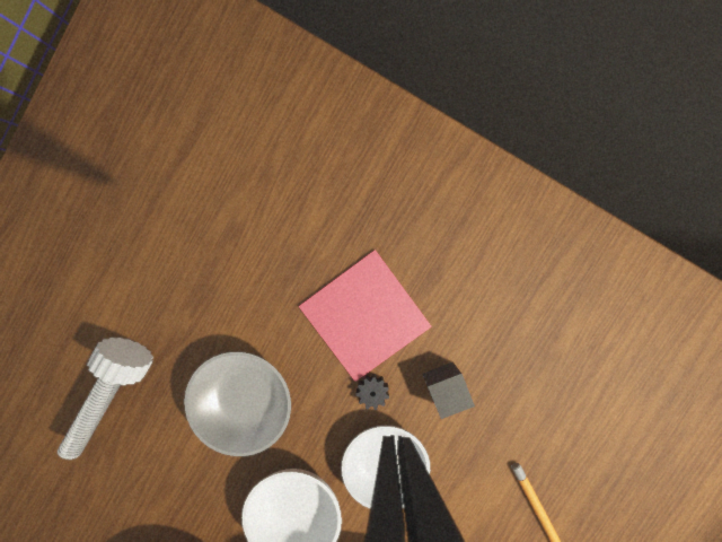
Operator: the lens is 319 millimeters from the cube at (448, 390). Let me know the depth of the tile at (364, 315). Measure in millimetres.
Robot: 345
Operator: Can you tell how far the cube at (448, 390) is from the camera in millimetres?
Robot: 319
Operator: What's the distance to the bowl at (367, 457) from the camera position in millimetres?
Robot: 355
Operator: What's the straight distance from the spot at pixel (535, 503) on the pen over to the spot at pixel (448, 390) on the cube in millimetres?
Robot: 158
